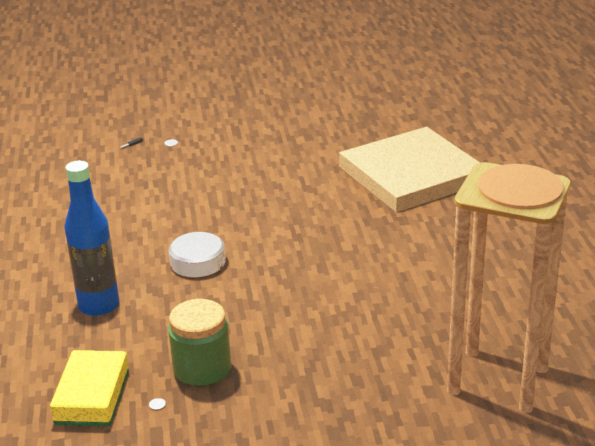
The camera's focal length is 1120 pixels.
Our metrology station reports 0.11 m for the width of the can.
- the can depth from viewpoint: 2.23 m
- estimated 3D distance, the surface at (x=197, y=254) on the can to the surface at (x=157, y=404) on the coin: 0.4 m
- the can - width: 0.11 m
